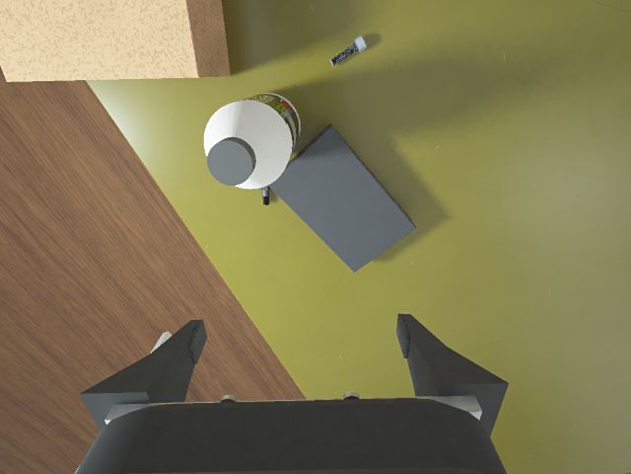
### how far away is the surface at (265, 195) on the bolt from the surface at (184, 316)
My estimate is 1.486 meters.

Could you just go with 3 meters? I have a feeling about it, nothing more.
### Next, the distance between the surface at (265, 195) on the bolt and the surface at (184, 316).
Just about 1.486 meters.

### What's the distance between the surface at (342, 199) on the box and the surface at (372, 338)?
Looks like 0.243 meters.

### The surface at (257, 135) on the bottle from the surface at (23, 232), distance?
About 1.79 meters, straight-line.

